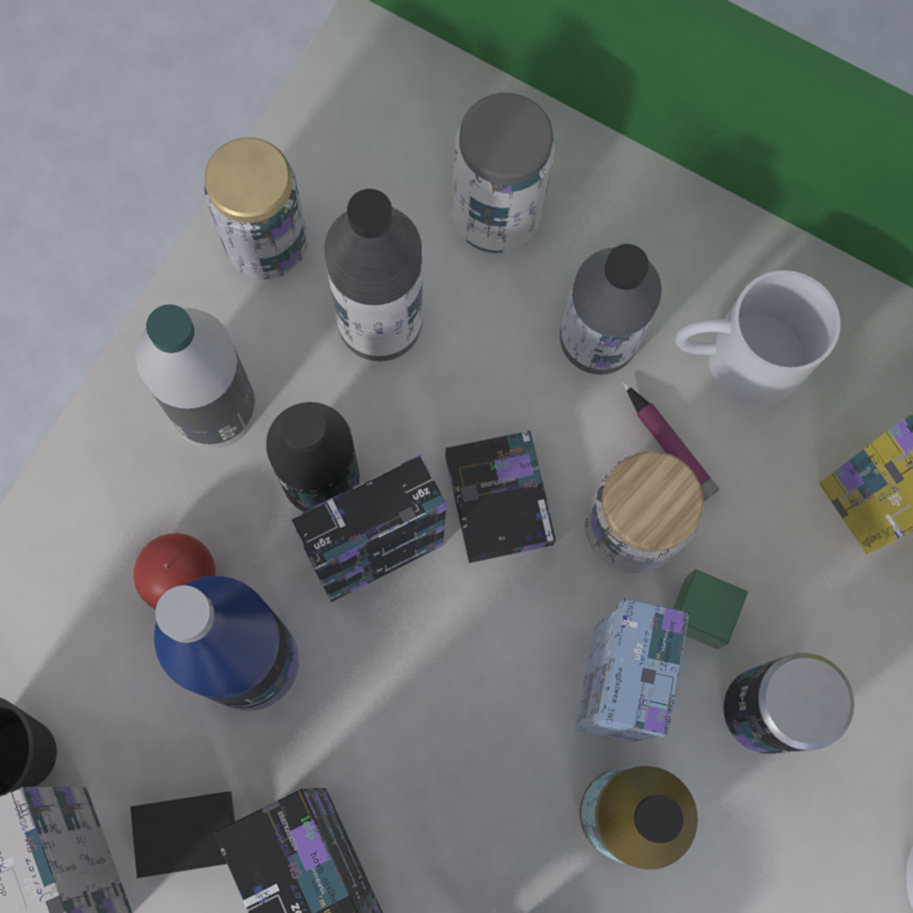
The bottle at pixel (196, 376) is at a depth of 37 inches.
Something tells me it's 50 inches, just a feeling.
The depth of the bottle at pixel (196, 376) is 37 inches.
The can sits 36 inches from the camera.
